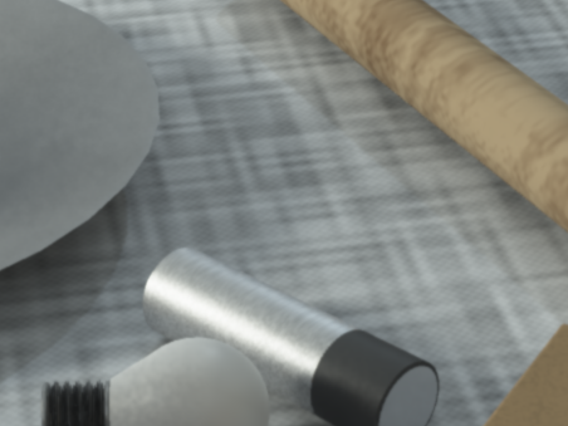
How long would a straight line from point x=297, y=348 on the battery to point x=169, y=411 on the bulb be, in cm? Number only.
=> 3.9
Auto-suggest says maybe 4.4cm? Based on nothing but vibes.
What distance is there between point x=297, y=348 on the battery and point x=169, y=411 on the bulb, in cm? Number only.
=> 3.9
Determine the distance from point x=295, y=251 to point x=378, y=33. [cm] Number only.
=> 8.6
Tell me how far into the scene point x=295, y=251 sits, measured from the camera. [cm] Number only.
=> 51.1
